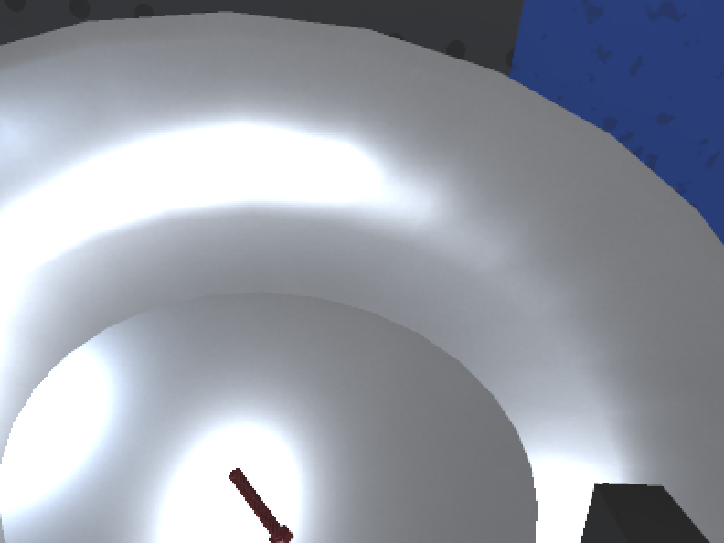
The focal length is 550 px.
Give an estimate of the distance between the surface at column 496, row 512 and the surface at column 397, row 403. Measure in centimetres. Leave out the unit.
3.6

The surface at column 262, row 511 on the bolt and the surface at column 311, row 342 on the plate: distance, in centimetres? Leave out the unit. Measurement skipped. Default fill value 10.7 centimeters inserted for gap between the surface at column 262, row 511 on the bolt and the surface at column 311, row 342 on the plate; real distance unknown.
3.9

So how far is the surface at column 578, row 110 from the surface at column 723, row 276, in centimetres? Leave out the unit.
3.6

